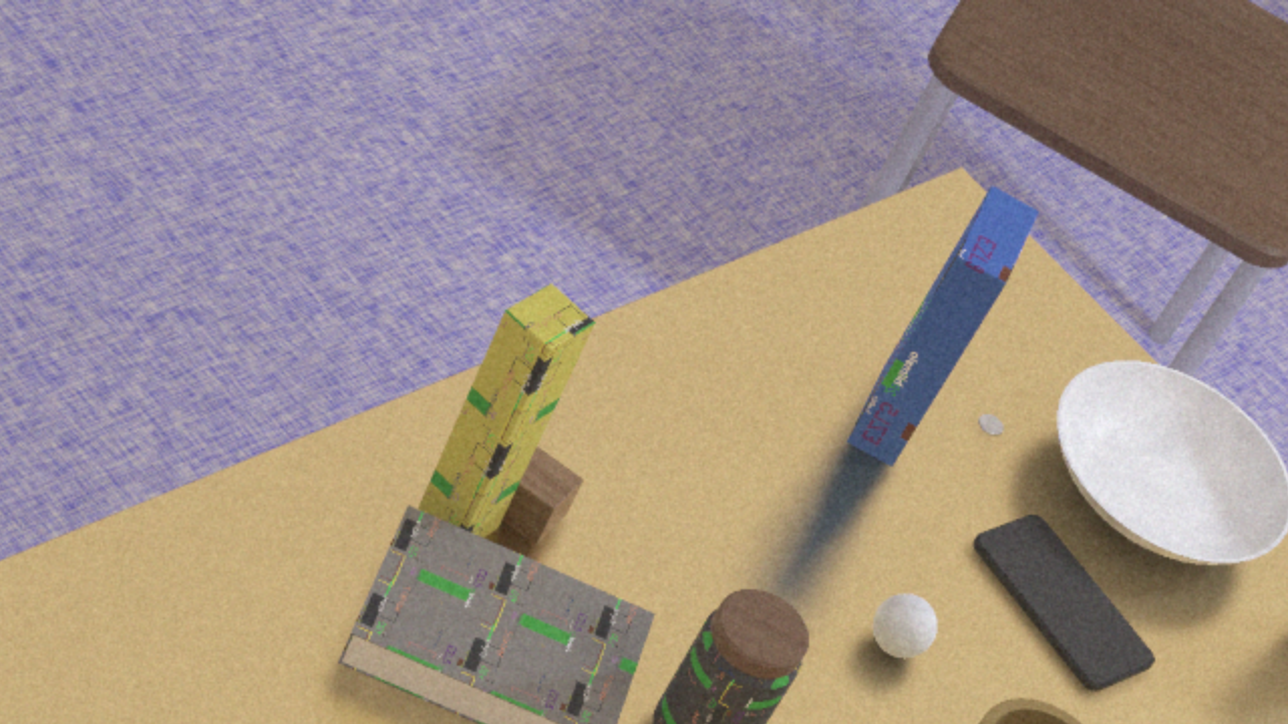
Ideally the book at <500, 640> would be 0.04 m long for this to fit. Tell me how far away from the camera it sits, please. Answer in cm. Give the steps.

Real size ≈ 17.0 cm
Opposite edges: (372, 583), (626, 694)
Apparent size = √((626 - 372)² + (694 - 583)²) = 277 px
Focal length ≈ 2820 px
Depth = focal length × real size / apparent size = 2820 × 17.0 / 277 = 173.1 cm
